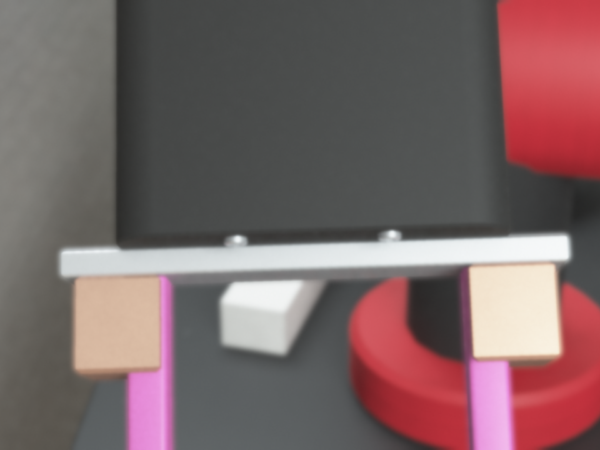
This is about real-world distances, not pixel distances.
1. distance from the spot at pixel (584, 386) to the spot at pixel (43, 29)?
59.7 cm
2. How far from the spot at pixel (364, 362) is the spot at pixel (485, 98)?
40.9 cm
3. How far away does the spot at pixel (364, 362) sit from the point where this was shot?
69.6 cm
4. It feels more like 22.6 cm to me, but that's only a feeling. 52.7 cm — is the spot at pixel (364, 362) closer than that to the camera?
no
